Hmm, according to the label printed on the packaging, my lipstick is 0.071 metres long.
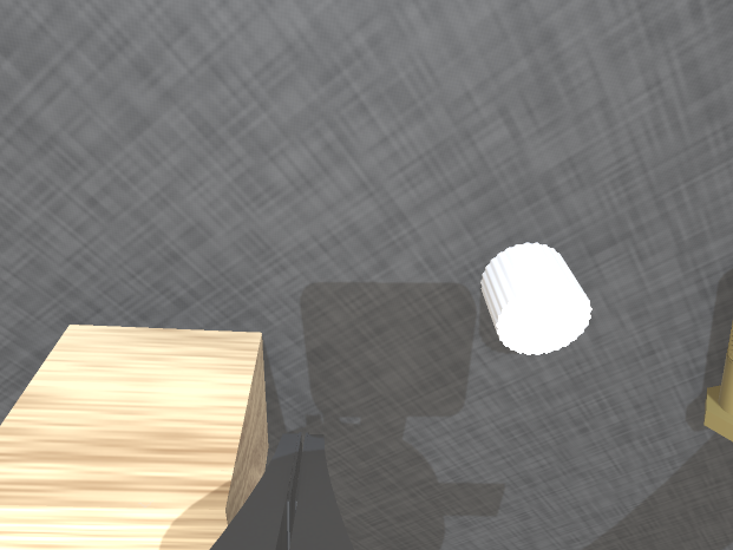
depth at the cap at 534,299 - 0.115 metres
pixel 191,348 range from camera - 0.134 metres
